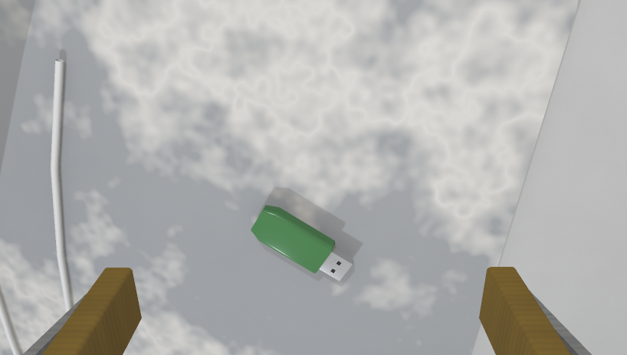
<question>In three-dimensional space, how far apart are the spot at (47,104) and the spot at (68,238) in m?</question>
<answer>0.074 metres</answer>
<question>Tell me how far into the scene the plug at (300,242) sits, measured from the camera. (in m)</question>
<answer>0.216 metres</answer>
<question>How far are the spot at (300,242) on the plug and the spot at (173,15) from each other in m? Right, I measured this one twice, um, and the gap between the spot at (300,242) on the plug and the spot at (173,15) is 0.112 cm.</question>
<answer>It looks closer to 0.112 metres, so I'd double-check that 0.112 cm.</answer>
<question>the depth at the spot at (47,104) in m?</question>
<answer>0.222 metres</answer>
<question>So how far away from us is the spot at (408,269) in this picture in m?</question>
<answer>0.221 metres</answer>
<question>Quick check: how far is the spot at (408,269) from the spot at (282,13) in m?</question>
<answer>0.127 metres</answer>
